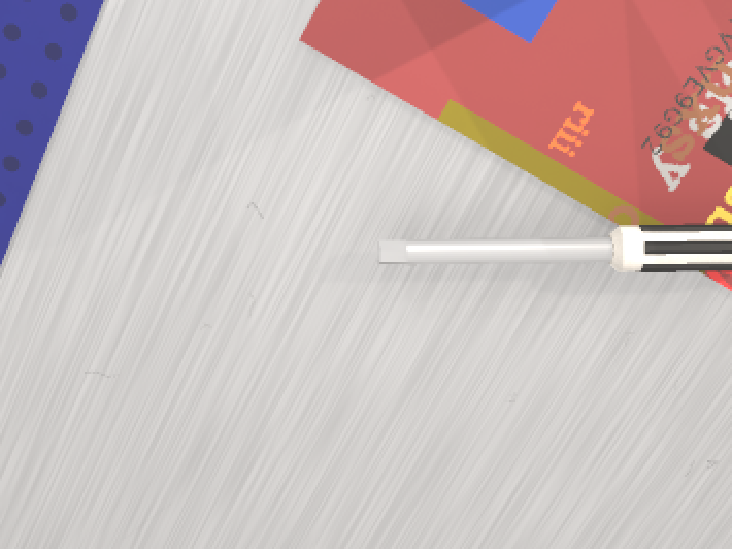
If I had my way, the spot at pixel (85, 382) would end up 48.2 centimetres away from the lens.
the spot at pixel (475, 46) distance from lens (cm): 31
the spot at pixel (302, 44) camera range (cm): 31.2
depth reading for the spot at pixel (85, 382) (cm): 36
